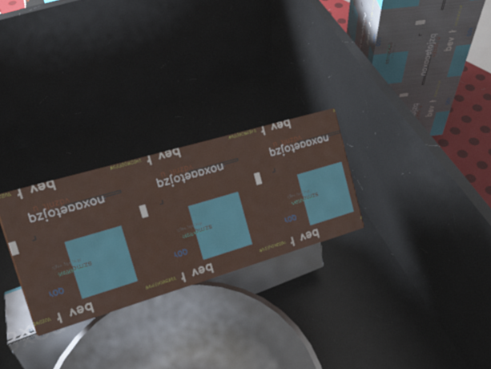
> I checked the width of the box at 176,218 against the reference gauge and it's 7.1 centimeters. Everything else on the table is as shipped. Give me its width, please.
7.1 centimeters
